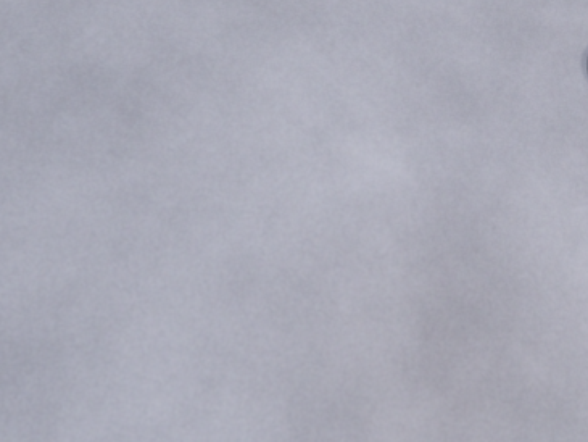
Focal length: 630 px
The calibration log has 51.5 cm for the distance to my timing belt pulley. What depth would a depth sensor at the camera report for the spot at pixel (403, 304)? 15.5 cm
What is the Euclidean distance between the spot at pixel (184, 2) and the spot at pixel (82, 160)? 5.3 cm
